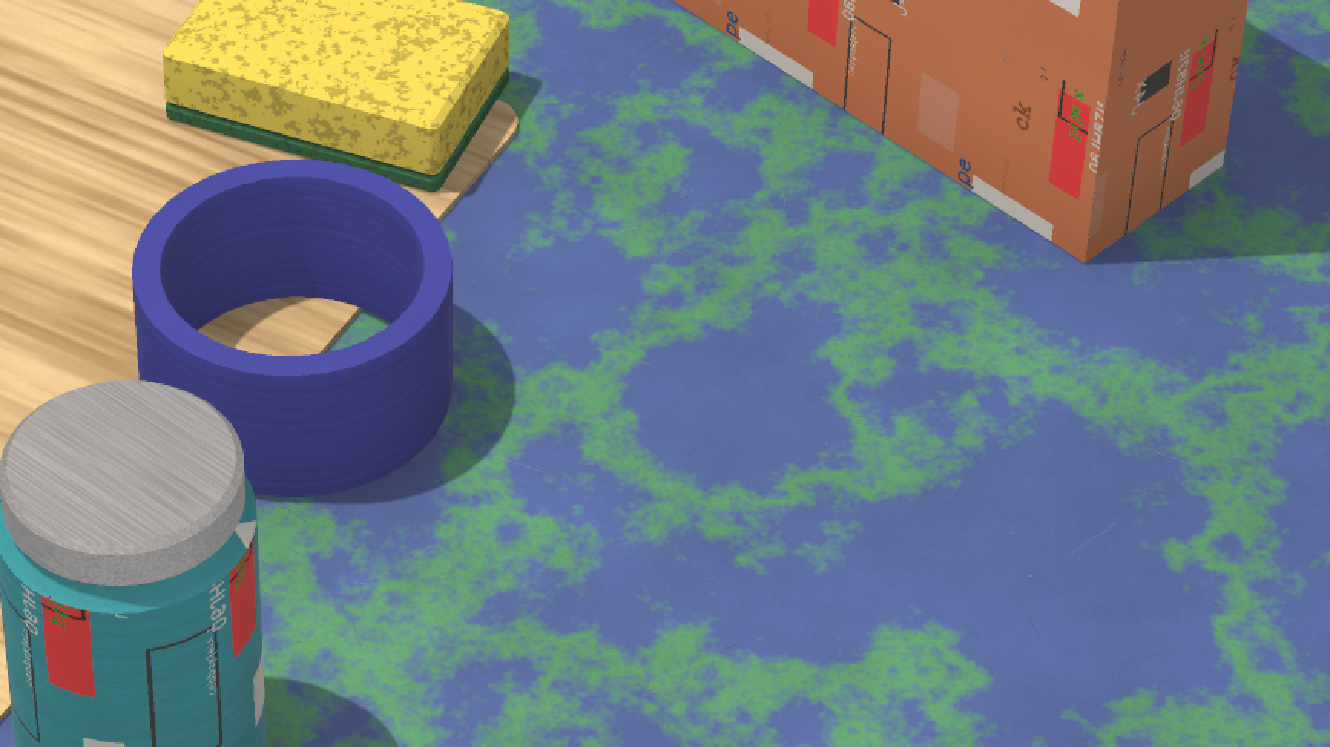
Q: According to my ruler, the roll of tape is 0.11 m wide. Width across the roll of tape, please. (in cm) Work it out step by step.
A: Actual size: about 11.0 cm (as stated)
Answer: 11.0 cm
